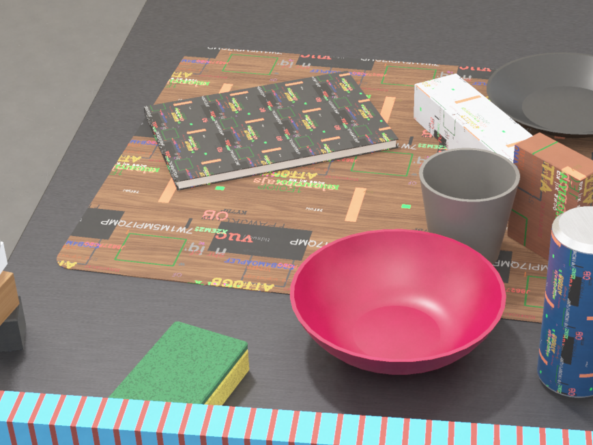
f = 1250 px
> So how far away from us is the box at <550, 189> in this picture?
38.7 inches
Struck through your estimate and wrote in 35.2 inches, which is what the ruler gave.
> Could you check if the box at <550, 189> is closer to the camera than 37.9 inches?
yes
